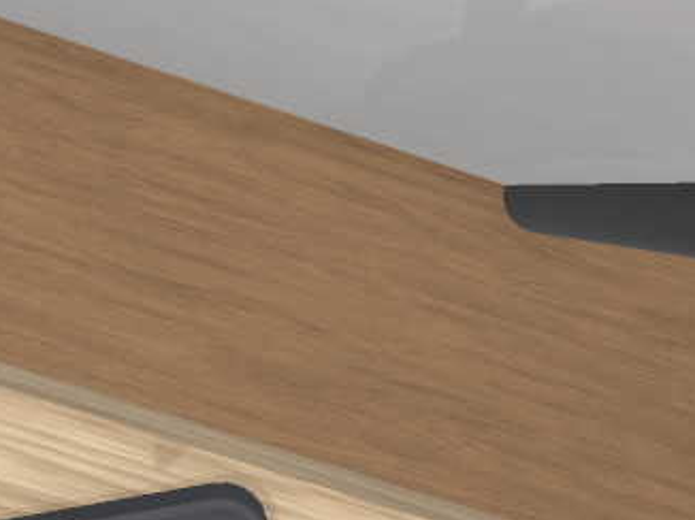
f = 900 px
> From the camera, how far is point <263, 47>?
0.624m.
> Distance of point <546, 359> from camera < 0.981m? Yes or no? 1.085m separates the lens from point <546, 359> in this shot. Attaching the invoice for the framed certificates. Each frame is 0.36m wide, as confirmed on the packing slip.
No.
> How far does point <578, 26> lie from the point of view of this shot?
0.347m.
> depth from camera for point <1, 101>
0.993m.
